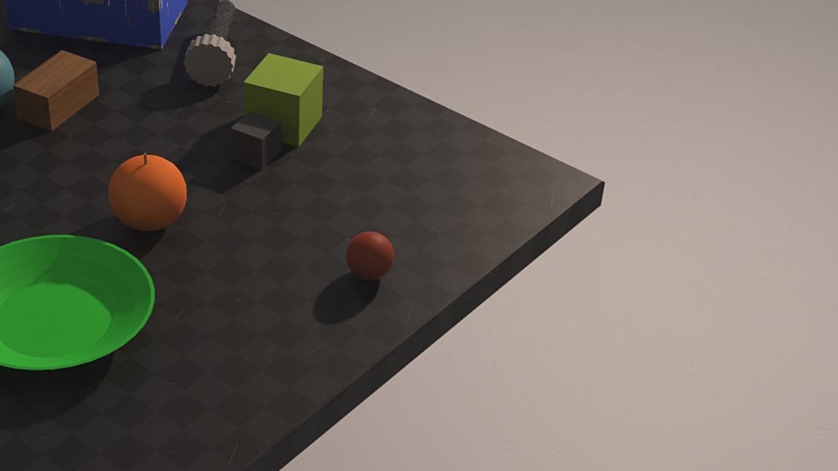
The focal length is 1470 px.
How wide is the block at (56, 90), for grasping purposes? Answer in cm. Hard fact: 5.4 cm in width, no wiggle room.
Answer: 5.4 centimetres
